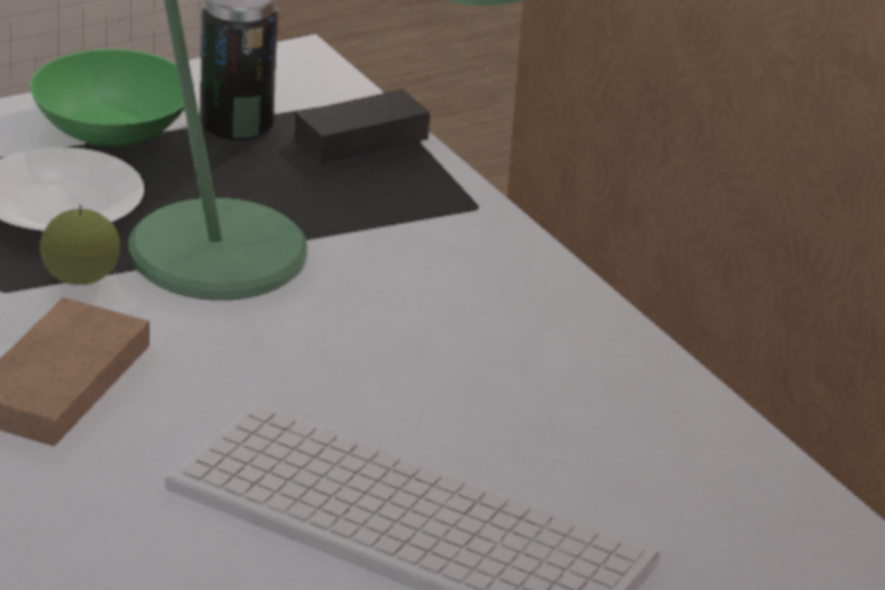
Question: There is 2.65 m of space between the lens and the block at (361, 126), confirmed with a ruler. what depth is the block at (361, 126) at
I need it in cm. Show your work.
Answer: Distance = 265.0 cm (from the question)
No estimate is needed, so the answer is 265.0 cm.
